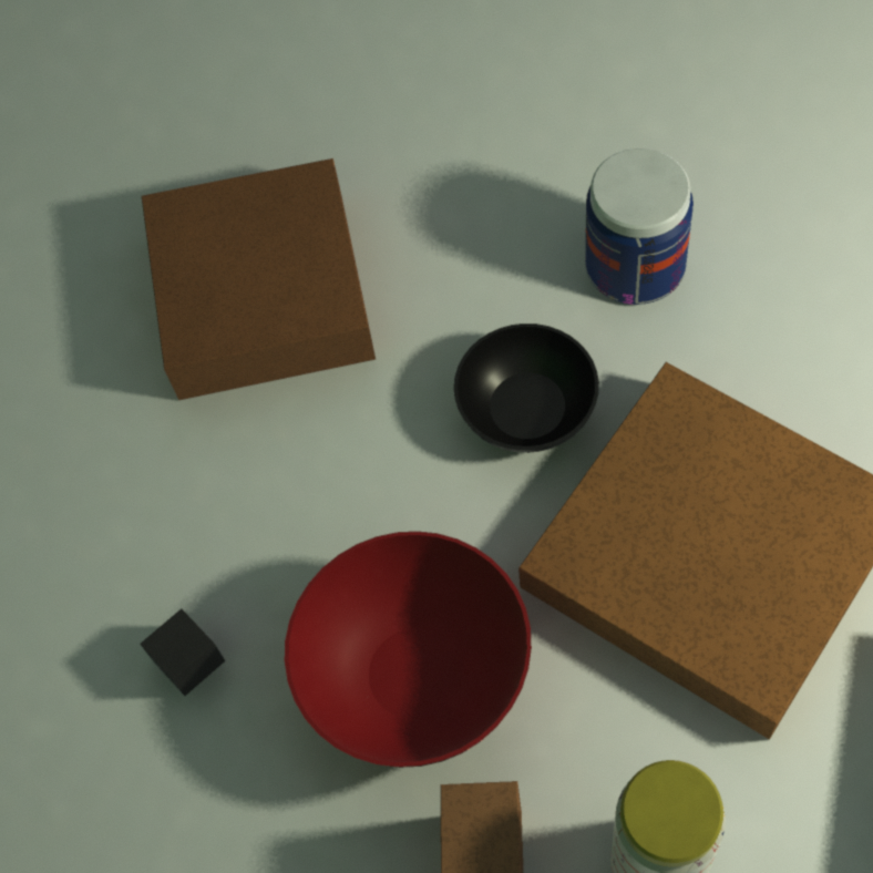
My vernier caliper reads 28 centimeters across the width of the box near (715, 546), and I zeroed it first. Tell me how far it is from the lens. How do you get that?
Actual span = 28.0 cm (as stated)
Edges: (590, 467), (841, 618)
Apparent span = √((841 - 590)² + (618 - 467)²) = 293 px
Focal length ≈ 1490 px
Distance from the camera = focal length × actual span / apparent span = 1490 × 28.0 / 293 = 142.4 cm
